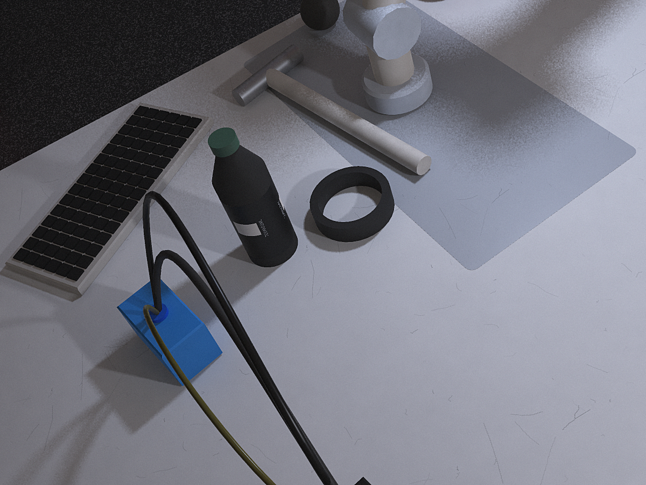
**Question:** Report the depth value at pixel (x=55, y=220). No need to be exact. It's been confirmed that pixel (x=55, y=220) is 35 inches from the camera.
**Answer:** 35 inches

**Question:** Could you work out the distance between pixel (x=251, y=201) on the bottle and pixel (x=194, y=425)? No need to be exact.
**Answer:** 7 inches

